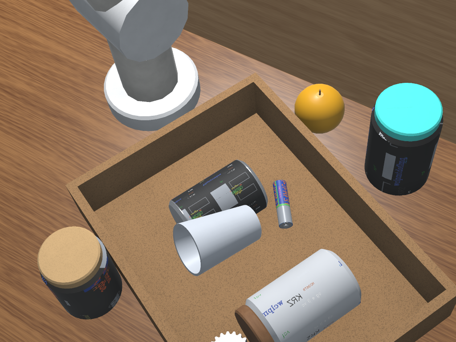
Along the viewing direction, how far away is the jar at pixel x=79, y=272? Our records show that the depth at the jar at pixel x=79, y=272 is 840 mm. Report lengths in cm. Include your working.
Depth: about 84.0 cm, as given
No estimate is needed, so the answer is 84.0 cm.
